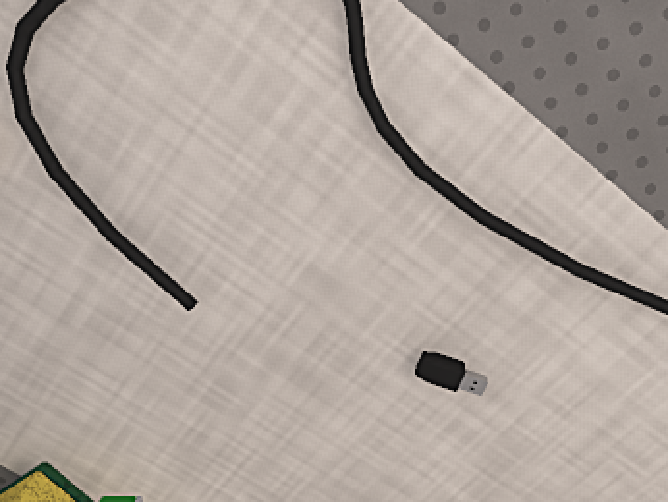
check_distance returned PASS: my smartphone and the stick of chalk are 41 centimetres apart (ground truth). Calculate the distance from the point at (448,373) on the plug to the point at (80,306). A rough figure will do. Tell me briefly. Close to 17 centimetres.
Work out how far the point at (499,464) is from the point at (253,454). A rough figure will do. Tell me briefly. Approximately 13 centimetres.
